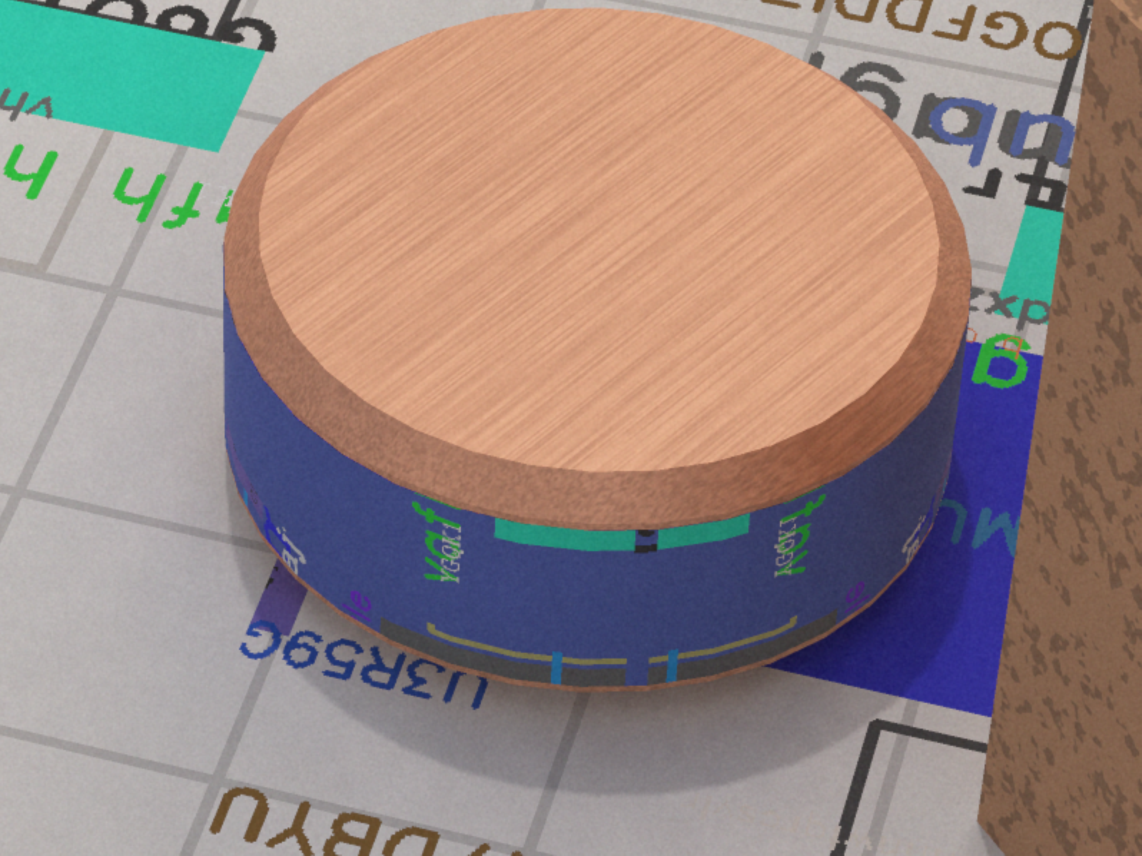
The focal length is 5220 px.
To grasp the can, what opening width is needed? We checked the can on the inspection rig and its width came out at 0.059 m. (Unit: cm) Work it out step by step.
True size ≈ 5.9 cm, as given
Answer: 5.9 cm
